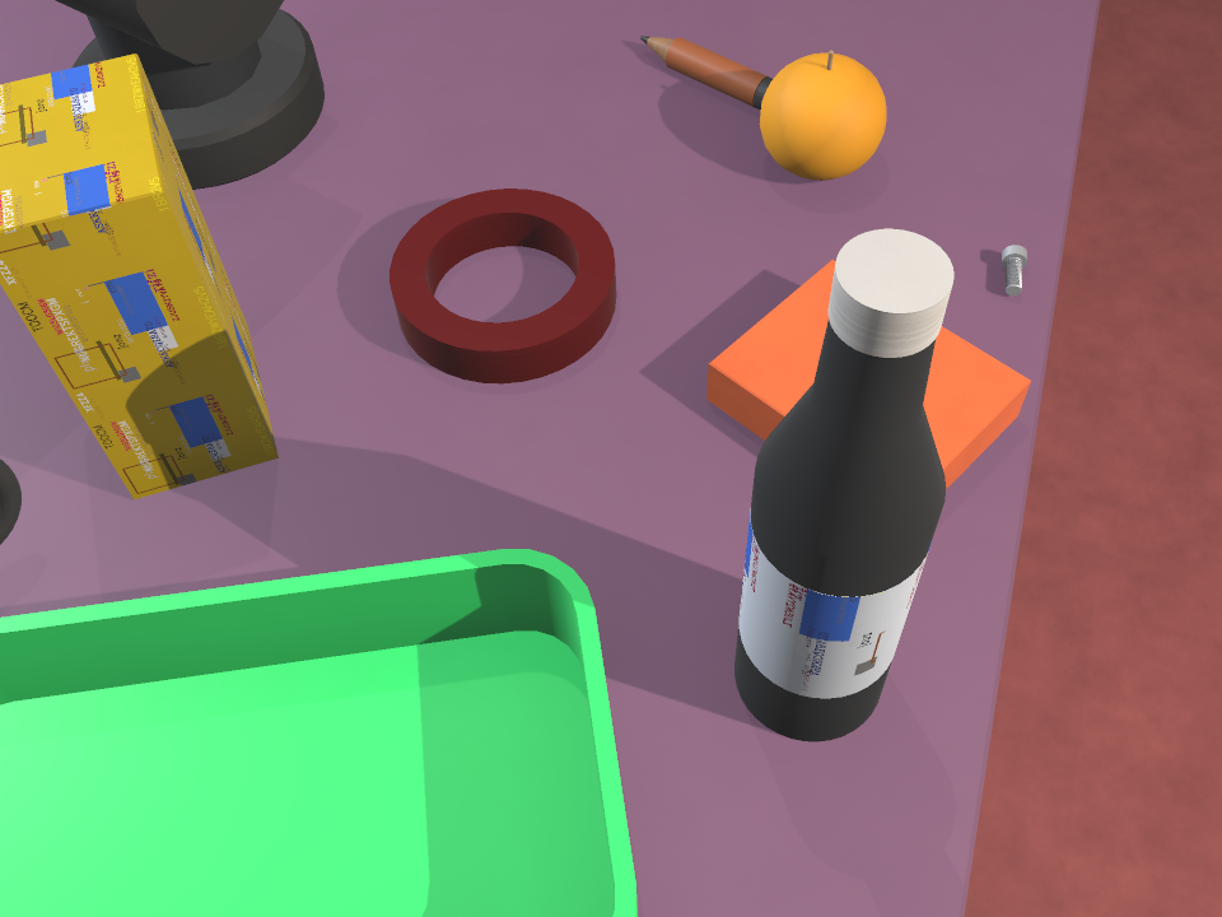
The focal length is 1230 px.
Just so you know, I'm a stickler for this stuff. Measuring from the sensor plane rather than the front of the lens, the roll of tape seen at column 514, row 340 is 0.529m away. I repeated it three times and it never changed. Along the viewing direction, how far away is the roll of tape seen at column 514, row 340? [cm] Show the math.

Distance ≈ 52.9 cm (from the question)
So the depth is 52.9 cm.
